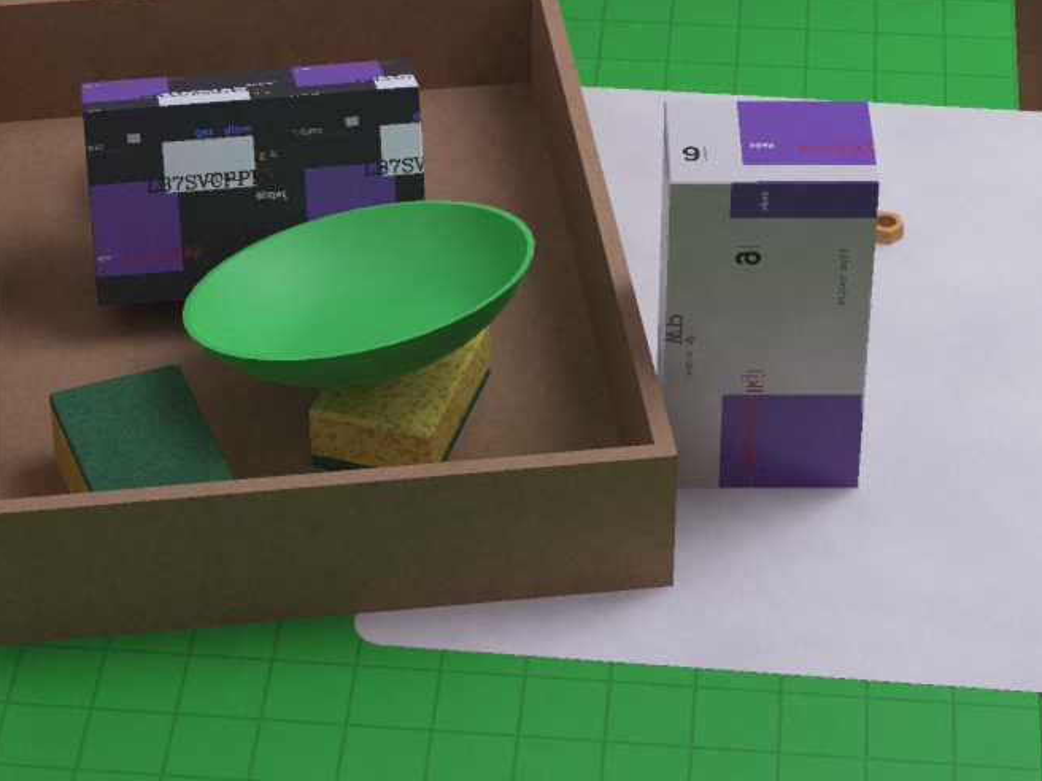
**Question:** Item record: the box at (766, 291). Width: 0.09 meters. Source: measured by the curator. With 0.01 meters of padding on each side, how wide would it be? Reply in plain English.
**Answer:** That comes to 0.11 meters.

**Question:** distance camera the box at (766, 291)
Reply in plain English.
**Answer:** That's 1.59 meters.

